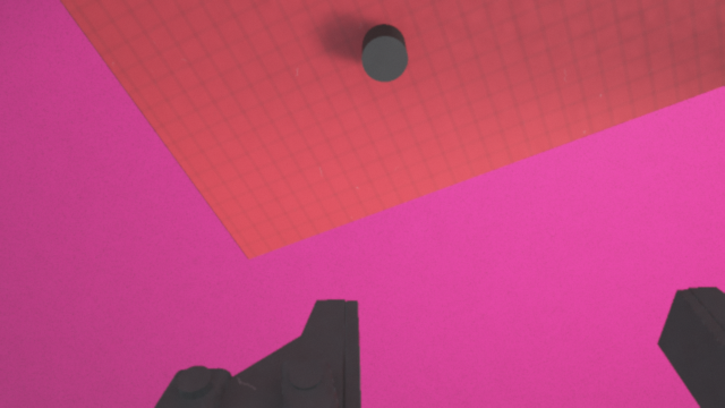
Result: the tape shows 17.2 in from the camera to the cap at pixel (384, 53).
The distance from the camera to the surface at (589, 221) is 81 in.
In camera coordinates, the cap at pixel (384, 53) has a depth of 17.2 in.
